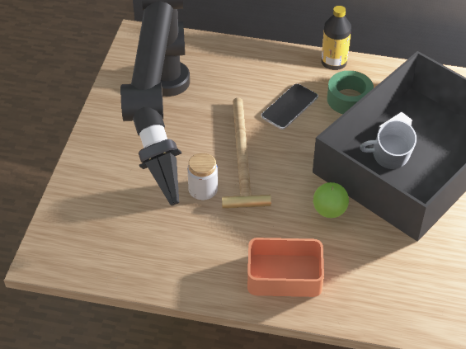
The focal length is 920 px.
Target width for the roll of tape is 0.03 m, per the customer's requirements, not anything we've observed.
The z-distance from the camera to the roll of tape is 2.33 m.
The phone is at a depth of 2.29 m.
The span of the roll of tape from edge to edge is 0.12 m.
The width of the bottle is 0.06 m.
